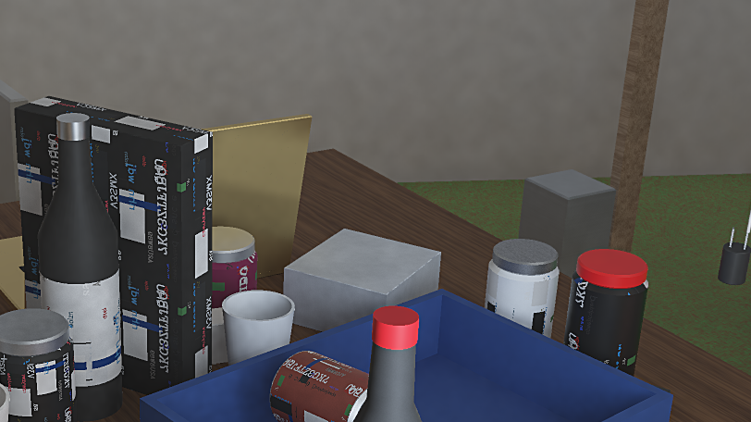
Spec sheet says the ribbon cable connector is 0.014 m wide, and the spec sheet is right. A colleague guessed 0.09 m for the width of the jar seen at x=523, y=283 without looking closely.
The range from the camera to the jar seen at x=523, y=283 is 1.4 m.
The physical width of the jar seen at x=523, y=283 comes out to 0.07 m.
